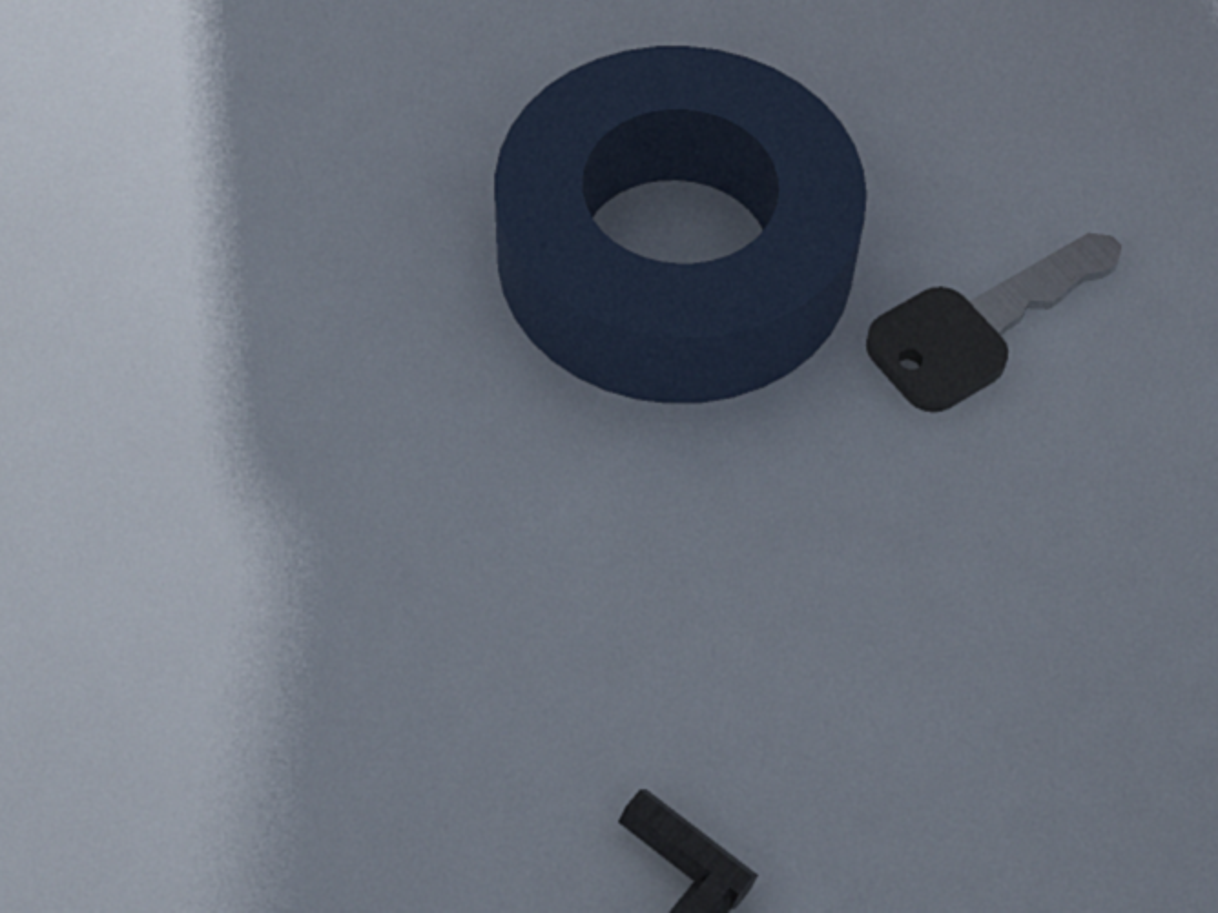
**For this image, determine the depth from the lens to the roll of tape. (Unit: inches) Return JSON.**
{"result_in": 12.7}

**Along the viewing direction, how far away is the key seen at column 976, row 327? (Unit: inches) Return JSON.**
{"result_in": 13.5}

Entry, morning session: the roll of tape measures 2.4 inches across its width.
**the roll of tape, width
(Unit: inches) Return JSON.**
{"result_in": 2.4}

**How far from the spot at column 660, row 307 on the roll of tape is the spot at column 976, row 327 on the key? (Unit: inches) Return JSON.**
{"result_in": 2.3}

